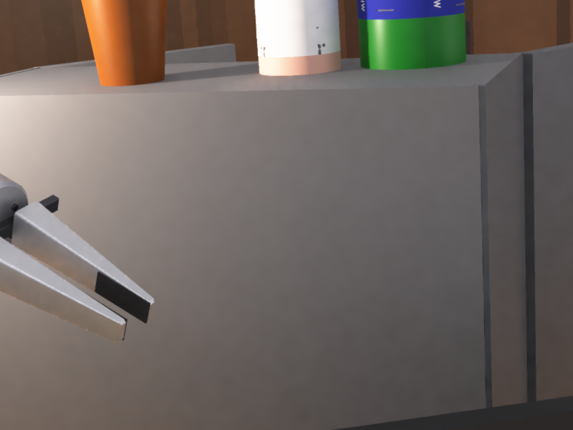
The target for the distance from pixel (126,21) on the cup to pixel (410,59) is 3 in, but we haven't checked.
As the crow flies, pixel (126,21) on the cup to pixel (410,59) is 9 in.
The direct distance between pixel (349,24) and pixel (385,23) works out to 106 in.
